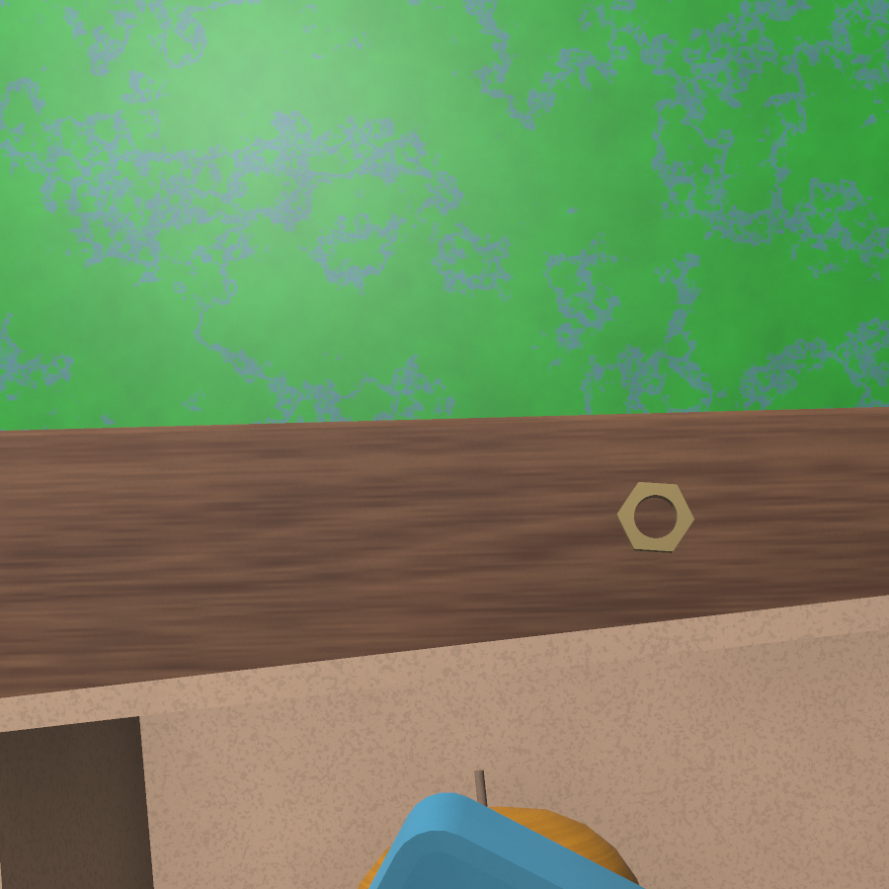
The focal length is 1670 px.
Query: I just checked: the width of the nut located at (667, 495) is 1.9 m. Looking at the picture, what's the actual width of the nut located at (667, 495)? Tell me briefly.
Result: About 1.9cm, going by the photo. Is 1.9 m a typo?
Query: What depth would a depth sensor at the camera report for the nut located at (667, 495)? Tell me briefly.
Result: 47.9cm from the camera.
